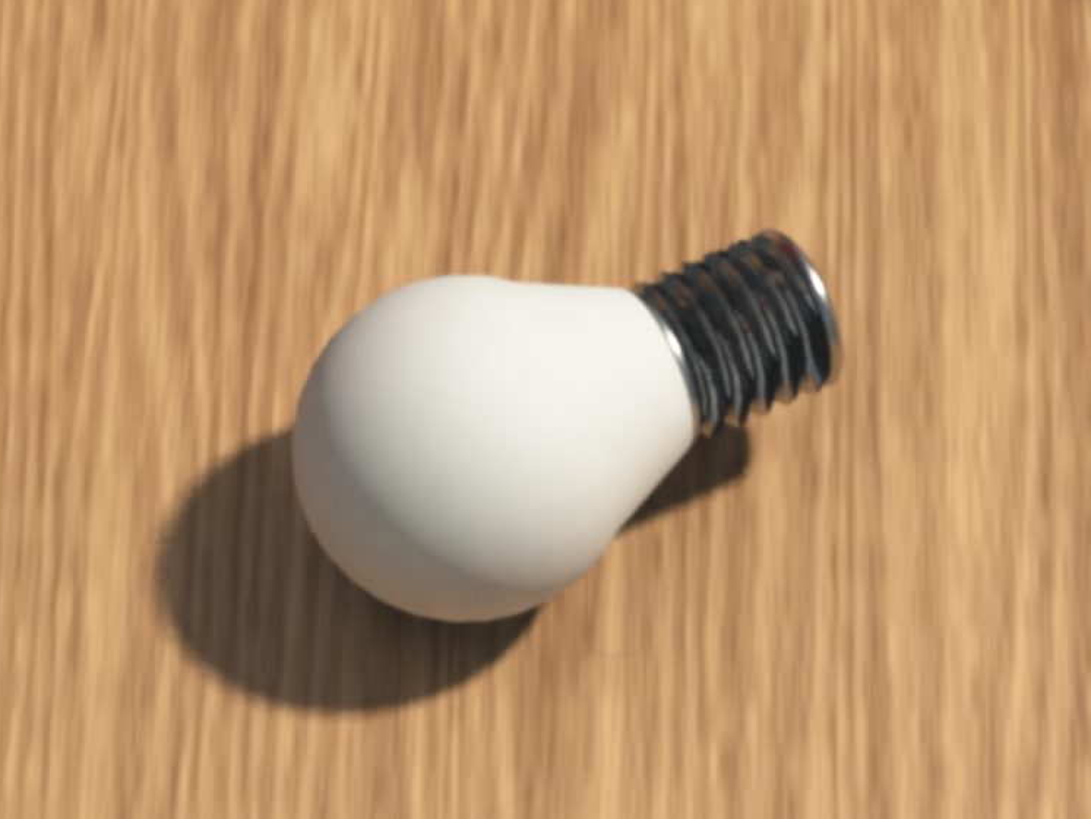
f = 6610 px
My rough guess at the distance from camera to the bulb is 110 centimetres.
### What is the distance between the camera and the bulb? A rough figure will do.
roughly 94 centimetres

